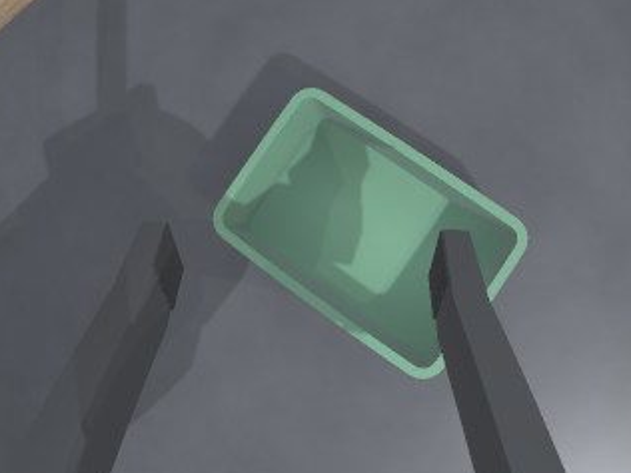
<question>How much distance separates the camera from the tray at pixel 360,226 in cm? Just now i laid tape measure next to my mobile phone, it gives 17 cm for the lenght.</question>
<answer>23 cm</answer>
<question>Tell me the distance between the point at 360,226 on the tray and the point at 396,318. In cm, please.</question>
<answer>4 cm</answer>
